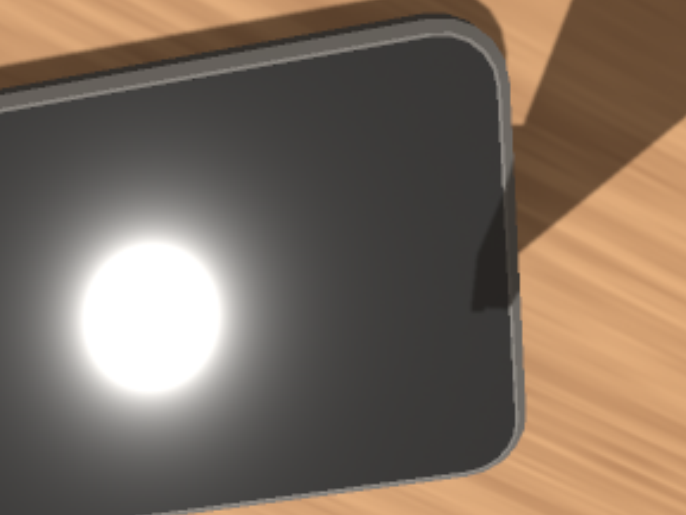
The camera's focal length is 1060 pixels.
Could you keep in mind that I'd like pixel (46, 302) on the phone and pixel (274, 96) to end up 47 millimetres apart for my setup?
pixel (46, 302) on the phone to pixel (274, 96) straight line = 44 millimetres
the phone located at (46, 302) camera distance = 149 millimetres
